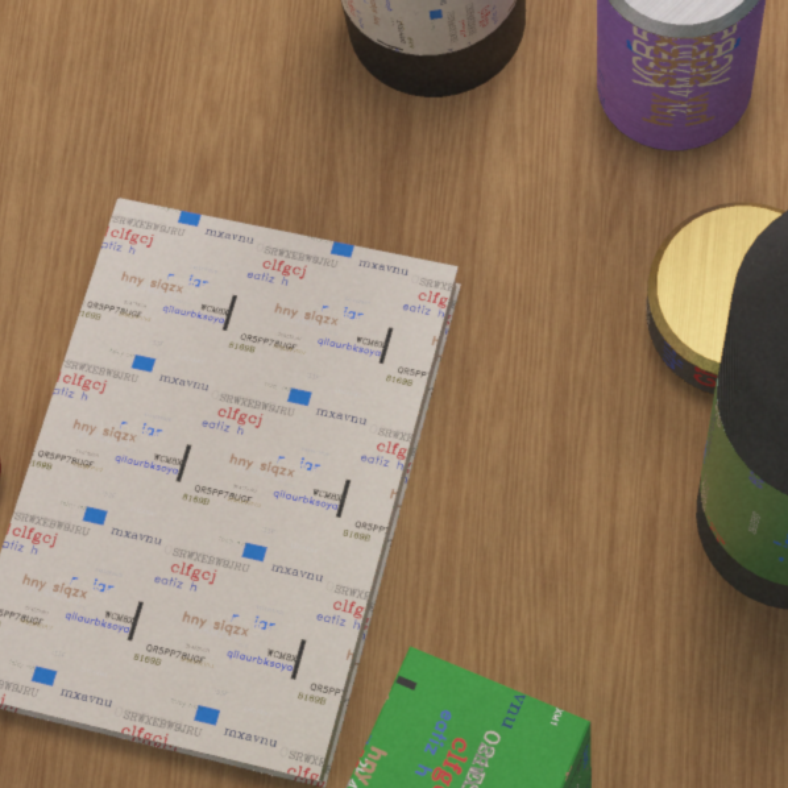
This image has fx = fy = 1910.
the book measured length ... 24.3 centimeters
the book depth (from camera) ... 84.8 centimeters
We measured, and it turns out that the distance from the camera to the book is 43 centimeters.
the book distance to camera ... 43 centimeters
